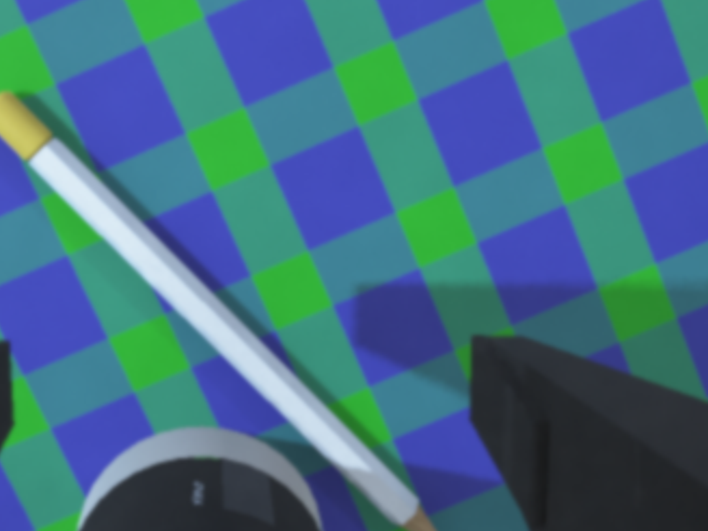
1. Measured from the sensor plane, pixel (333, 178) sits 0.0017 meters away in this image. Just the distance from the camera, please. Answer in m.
I think there's been a mix-up: it looks like 0.214 meters, not 0.0017 meters.
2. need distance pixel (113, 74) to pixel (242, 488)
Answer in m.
about 0.091 meters
